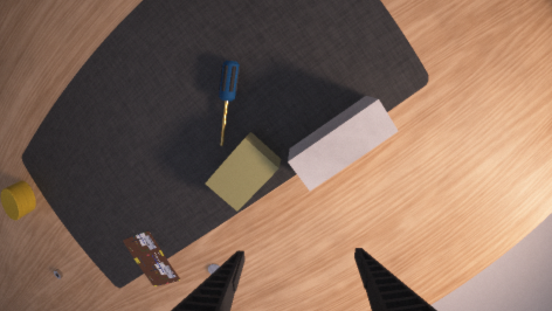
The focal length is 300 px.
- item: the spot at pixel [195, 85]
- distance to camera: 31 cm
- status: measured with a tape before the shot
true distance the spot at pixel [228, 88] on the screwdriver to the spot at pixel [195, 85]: 5 cm.
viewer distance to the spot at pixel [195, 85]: 31 cm.
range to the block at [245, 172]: 29 cm.
